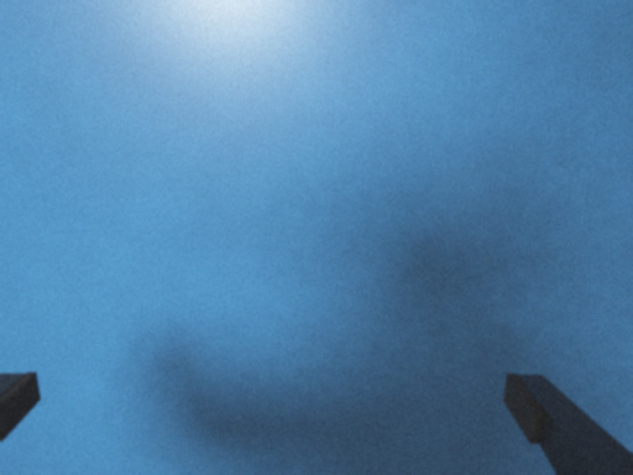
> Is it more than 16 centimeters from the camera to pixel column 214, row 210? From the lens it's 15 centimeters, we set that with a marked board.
no
